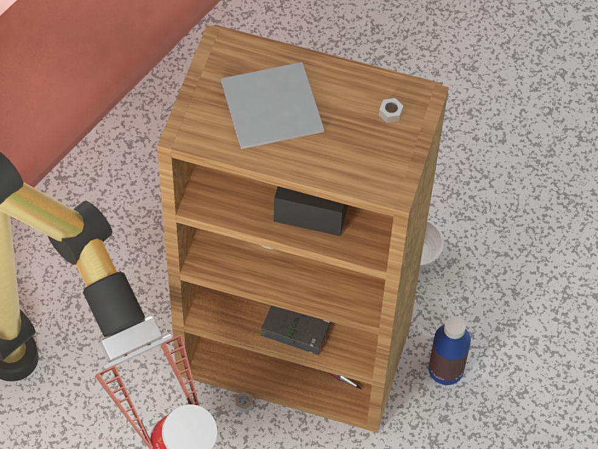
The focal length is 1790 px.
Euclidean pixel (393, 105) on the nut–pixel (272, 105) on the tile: 0.5 feet
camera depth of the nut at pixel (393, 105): 7.2 feet
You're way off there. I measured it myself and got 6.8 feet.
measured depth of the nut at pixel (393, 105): 6.8 feet
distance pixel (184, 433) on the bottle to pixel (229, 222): 0.9 feet
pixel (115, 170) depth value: 9 feet
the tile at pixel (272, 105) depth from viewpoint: 6.8 feet
